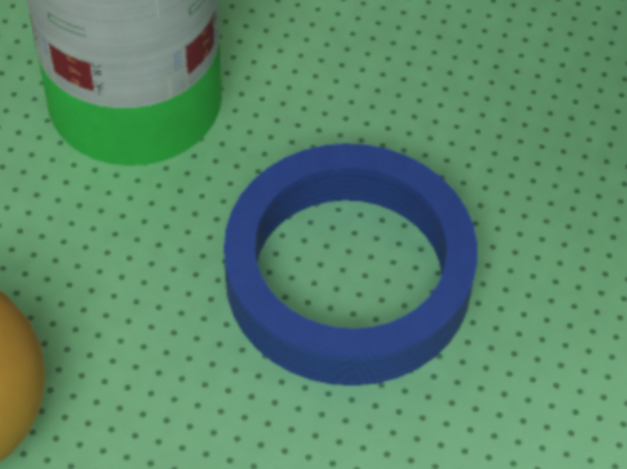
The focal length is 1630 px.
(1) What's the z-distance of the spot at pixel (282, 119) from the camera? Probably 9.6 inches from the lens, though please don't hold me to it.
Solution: Around 27.9 inches.
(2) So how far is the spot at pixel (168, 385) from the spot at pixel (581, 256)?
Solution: My estimate is 7 inches.
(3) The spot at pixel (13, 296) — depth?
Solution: That's 25.8 inches.
